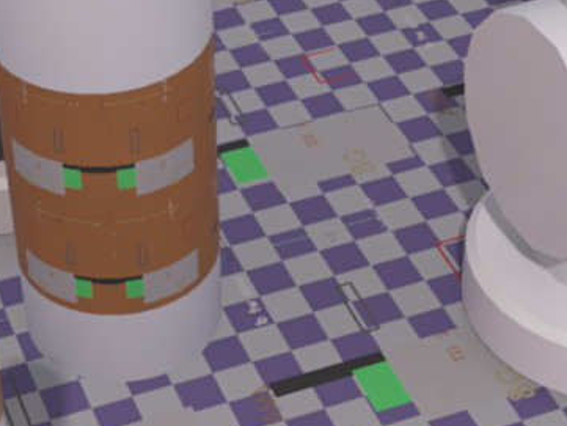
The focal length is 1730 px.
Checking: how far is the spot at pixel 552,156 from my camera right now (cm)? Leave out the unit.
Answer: 67.6
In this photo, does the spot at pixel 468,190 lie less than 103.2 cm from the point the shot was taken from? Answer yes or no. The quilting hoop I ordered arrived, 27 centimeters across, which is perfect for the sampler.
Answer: Yes
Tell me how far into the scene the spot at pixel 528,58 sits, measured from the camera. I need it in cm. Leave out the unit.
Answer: 67.1
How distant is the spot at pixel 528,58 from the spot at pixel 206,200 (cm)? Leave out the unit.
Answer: 14.1
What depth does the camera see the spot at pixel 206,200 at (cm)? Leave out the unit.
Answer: 70.7
